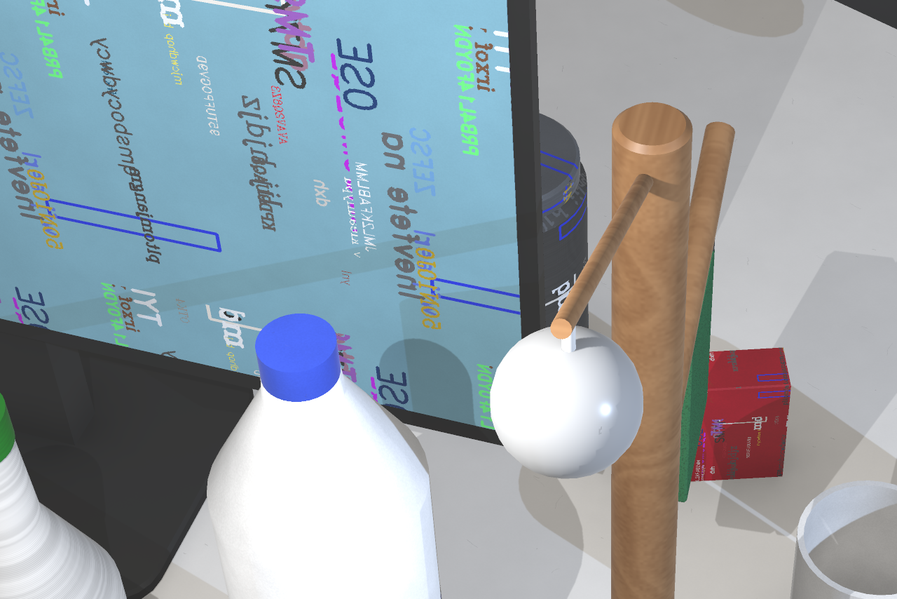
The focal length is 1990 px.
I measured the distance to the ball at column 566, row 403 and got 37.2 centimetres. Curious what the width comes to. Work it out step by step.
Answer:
Distance = 37.2 cm (as stated)
Endpoints: (490, 406), (642, 398)
Apparent size = sqrt((642 - 490)**2 + (406 - 398)**2) = 152 px
Actual size = distance * apparent size / focal length = 37.2 * 152 / 1990 = 2.8 cm
